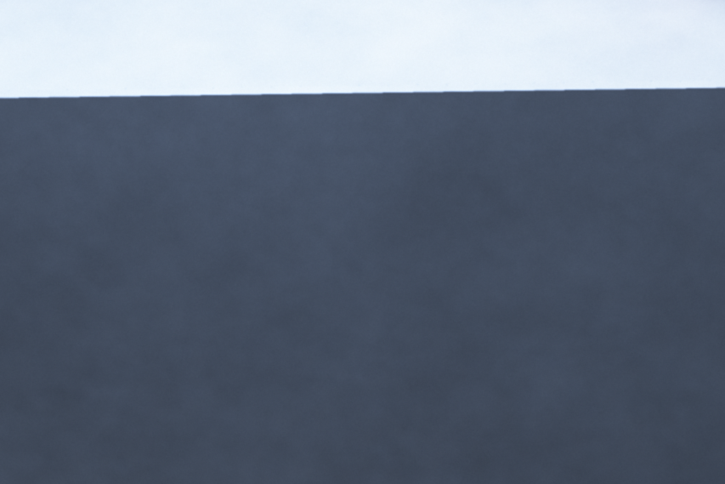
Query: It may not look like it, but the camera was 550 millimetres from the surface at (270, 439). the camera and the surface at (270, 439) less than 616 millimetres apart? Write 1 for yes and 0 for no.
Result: 1
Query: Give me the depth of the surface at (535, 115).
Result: 443 millimetres
